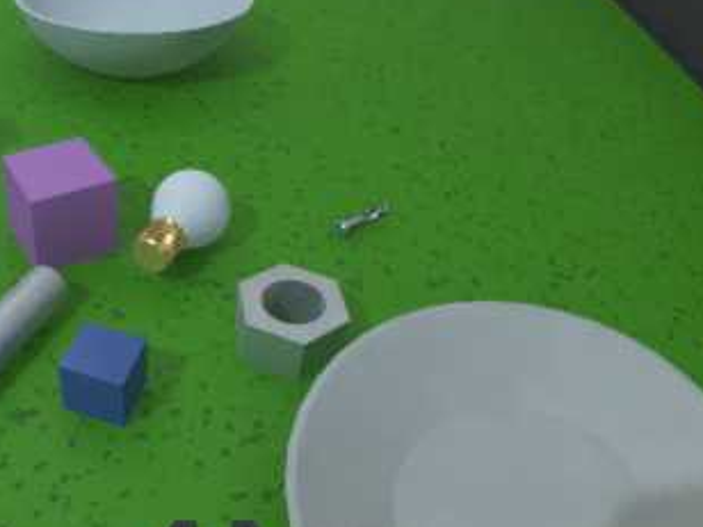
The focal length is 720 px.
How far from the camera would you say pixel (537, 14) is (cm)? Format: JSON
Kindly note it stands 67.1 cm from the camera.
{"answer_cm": 67.1}

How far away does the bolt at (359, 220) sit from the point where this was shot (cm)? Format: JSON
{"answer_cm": 34.2}

